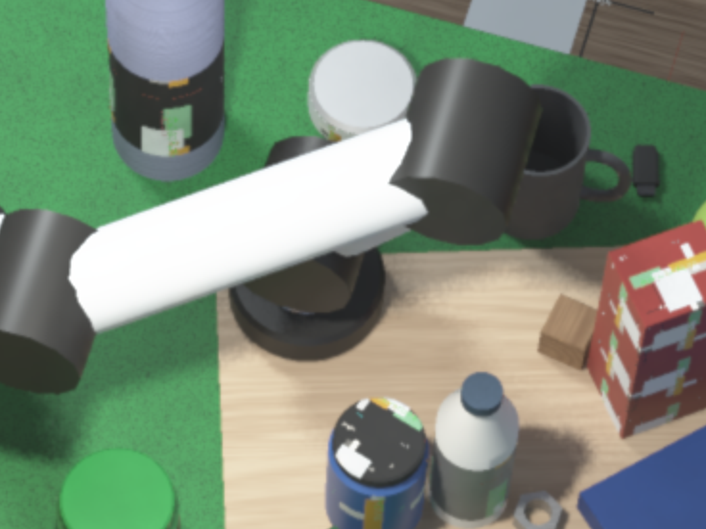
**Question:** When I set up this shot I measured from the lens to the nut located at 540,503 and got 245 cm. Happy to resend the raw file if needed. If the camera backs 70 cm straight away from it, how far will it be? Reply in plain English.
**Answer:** It works out to 315 cm.

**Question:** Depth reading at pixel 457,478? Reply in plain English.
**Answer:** 239 cm from the camera.

